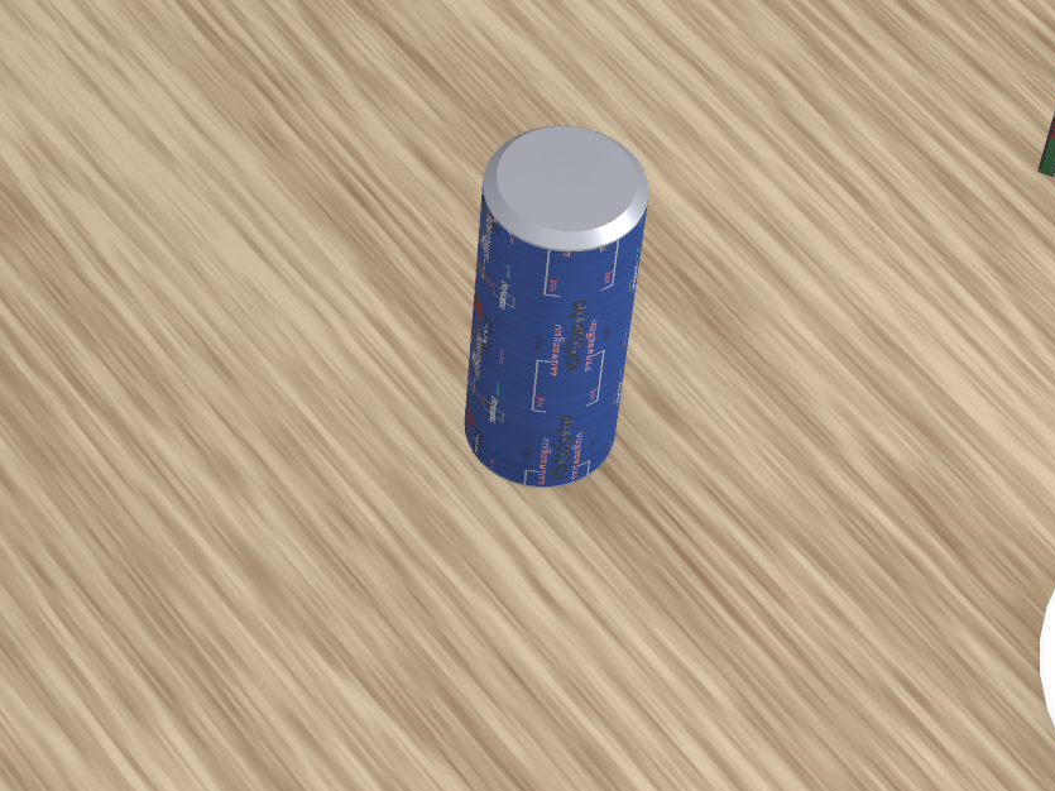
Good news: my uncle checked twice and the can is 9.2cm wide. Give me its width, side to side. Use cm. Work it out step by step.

Actual span = 9.2 cm, as given
No estimate is needed, so the answer is 9.2 cm.
